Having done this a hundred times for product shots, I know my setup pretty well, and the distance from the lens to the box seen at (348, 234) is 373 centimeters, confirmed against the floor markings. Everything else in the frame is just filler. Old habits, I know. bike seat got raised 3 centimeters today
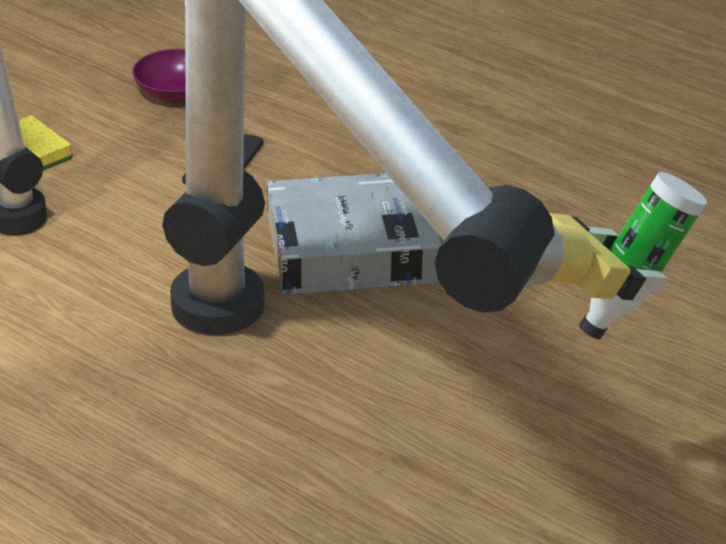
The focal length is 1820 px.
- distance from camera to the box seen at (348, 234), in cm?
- The answer is 373 centimeters.
